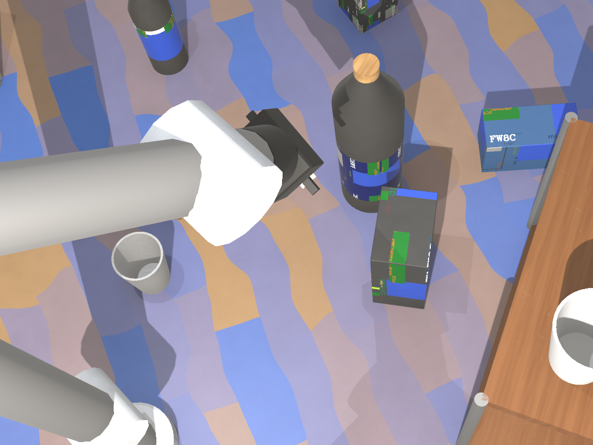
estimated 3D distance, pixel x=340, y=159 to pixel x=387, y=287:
7 inches
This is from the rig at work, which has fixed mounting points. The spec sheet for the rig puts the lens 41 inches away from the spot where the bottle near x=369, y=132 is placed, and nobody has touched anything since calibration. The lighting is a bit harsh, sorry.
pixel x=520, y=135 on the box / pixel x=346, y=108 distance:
12 inches
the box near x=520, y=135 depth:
47 inches
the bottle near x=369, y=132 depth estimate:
41 inches
